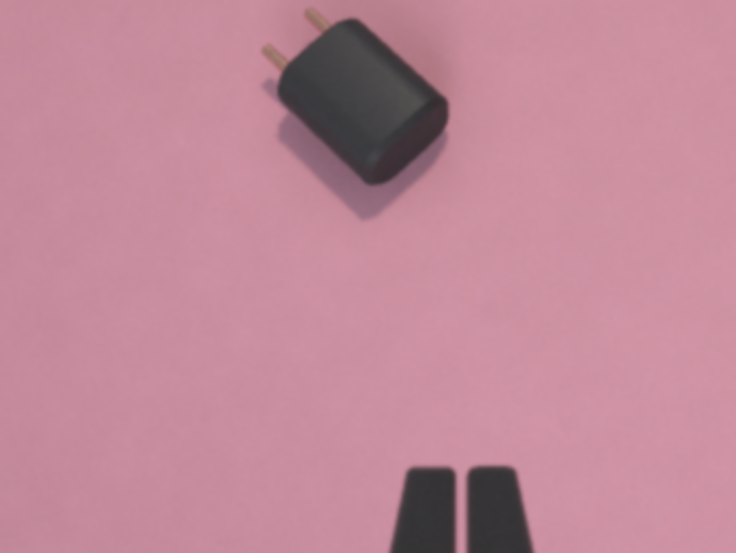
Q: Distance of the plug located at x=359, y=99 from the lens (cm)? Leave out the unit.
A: 40.1
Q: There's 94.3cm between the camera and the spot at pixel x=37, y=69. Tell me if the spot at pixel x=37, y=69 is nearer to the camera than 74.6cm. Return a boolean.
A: False
